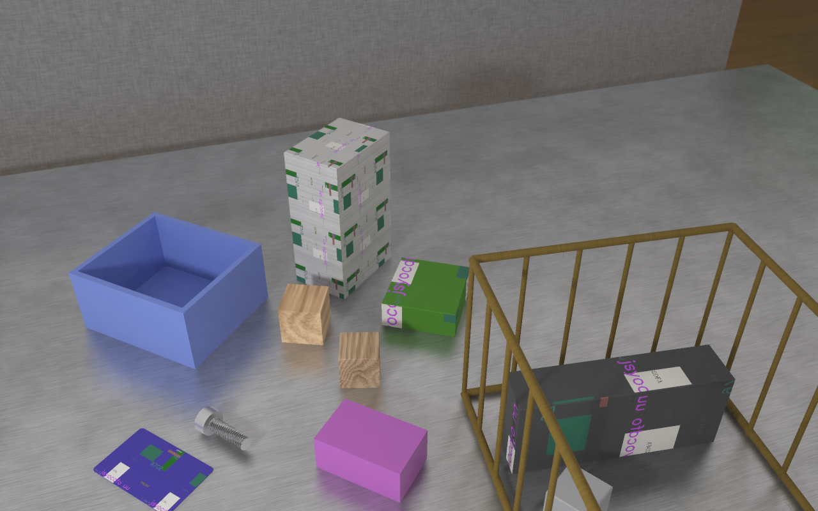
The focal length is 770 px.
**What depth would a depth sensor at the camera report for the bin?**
84.1 cm

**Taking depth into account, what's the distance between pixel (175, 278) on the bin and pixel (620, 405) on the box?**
49.3 cm

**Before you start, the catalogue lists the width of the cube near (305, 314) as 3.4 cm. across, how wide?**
3.4 cm

